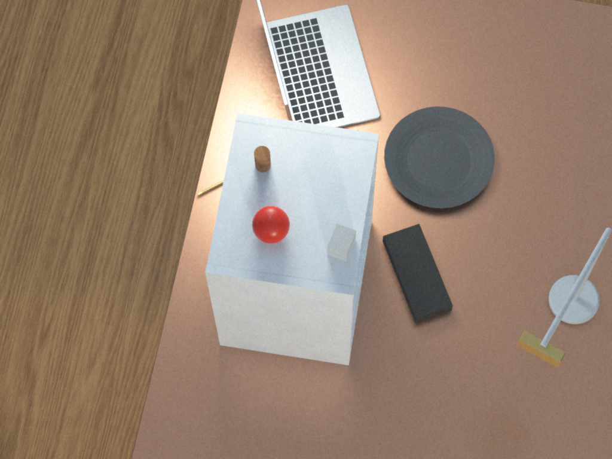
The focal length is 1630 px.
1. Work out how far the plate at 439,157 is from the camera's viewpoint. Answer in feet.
12.1 ft.
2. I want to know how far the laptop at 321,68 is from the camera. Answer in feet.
12.4 ft.
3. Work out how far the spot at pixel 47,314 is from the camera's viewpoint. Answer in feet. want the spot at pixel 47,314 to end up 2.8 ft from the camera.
14.4 ft.
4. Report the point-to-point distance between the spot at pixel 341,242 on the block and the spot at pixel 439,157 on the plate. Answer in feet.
2.3 ft.
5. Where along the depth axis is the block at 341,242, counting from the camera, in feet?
10.1 ft.
